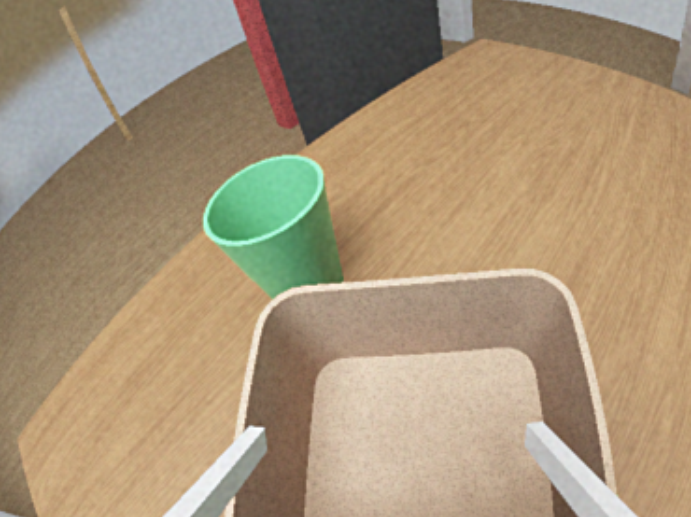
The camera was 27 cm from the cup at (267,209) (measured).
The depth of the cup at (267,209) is 27 cm.
